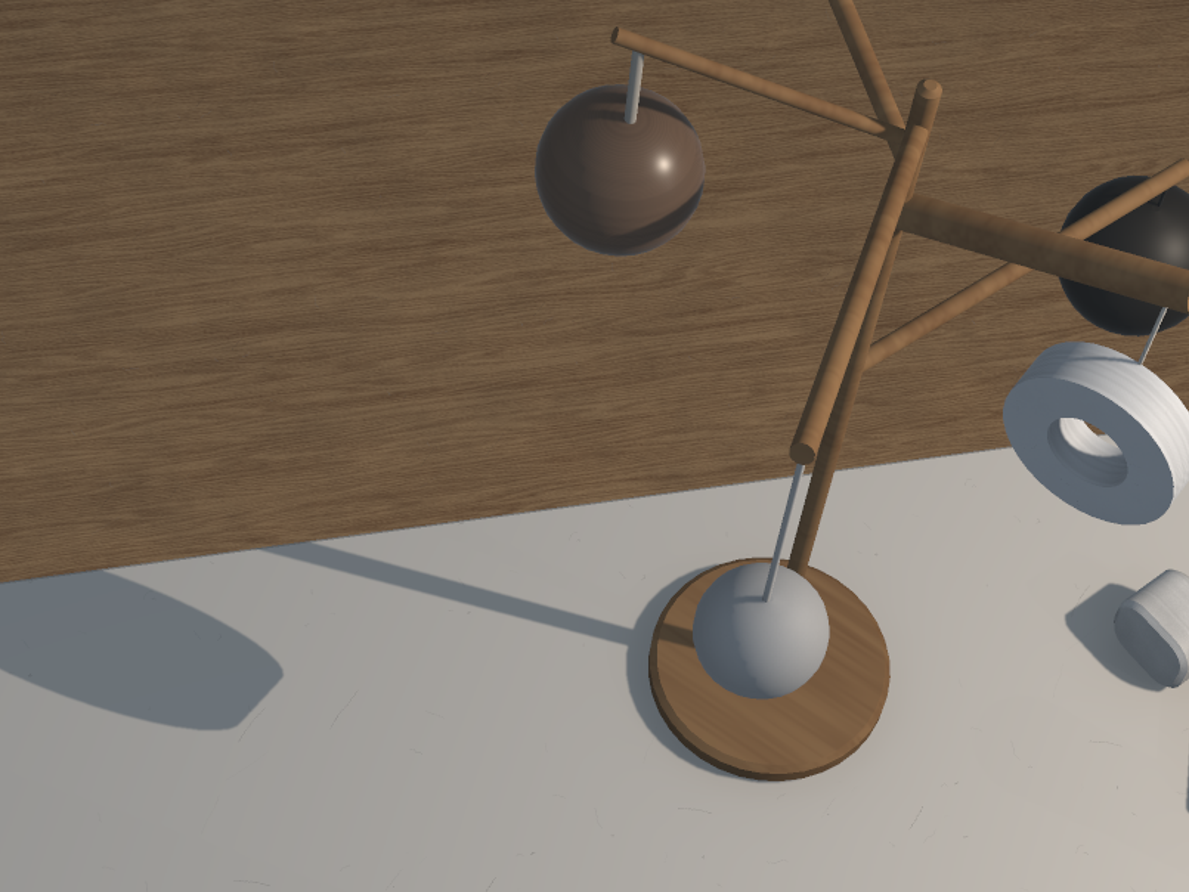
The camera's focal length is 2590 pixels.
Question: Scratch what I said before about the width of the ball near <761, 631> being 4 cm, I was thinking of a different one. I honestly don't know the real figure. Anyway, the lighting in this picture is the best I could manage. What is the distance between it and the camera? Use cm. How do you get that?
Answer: Actual size ≈ 4.1 cm
Opposite edges: (693, 630), (827, 630)
Size in pixels = 827 - 693 = 134 px
Depth = focal length × actual size / size in pixels = 2590 × 4.1 / 134 = 79.2 cm
